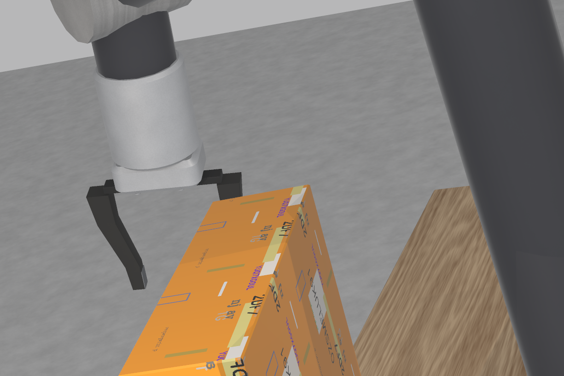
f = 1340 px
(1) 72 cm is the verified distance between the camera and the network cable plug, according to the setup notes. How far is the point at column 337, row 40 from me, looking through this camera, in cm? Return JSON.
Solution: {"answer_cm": 504.8}
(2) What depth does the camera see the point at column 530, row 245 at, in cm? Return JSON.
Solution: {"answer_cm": 61.8}
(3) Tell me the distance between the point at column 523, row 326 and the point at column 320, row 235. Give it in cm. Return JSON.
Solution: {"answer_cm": 11.8}
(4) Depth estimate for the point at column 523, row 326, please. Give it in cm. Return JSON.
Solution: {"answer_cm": 64}
